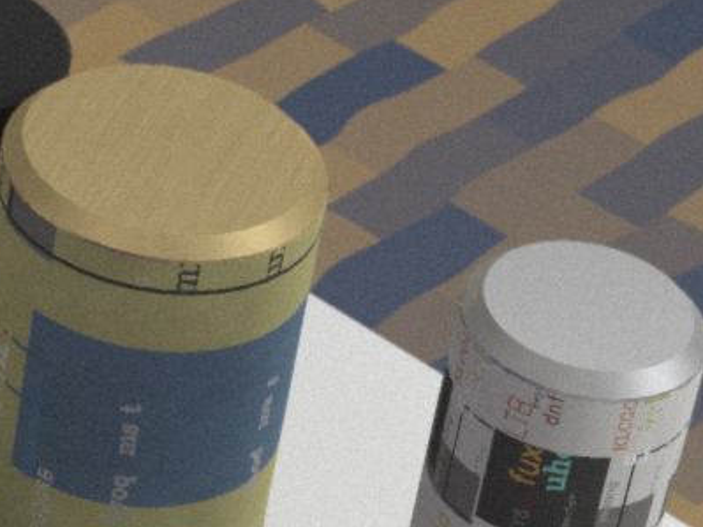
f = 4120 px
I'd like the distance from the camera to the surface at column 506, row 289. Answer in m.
0.861 m.
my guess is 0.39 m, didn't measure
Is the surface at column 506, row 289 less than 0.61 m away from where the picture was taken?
No.
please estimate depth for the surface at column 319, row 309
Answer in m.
1.072 m.
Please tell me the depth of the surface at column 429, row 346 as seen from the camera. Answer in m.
2.277 m.
